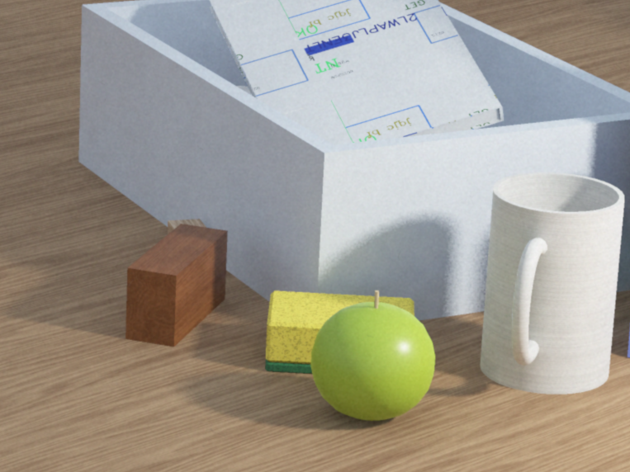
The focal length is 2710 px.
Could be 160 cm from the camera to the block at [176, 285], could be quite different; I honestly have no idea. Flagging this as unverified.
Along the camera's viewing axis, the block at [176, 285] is 166 cm out.
